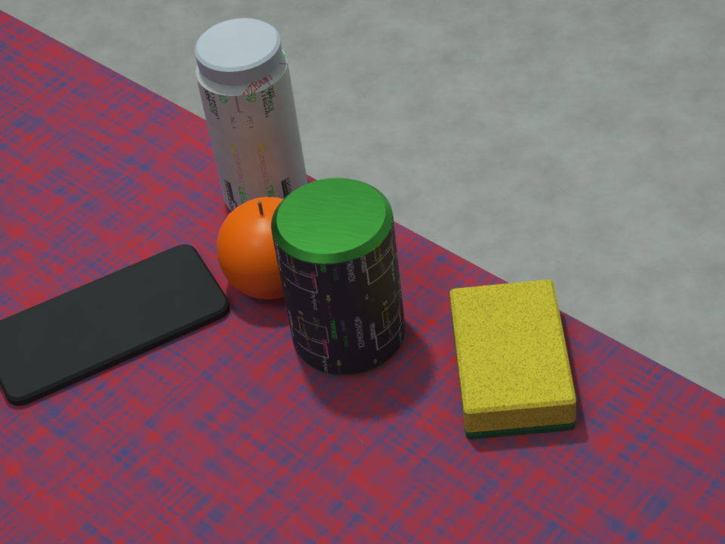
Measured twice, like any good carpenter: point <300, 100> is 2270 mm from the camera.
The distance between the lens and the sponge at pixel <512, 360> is 928 mm.
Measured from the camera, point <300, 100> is 2270 mm away.
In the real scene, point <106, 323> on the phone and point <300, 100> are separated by 1295 mm, point to point.
